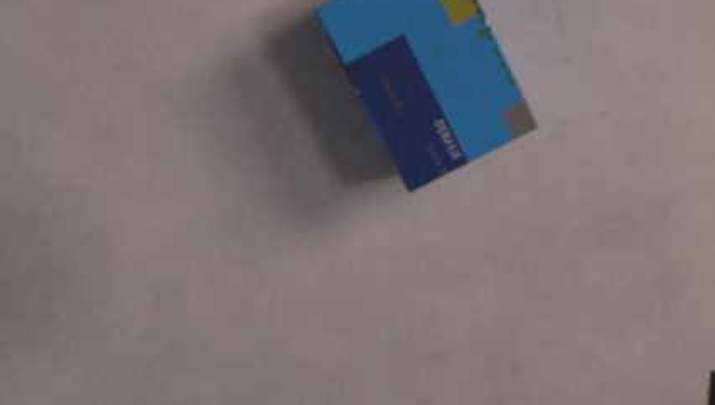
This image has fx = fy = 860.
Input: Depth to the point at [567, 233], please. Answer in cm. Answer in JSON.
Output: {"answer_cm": 29.5}
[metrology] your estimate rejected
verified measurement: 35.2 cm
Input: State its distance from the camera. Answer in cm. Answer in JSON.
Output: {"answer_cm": 35.2}
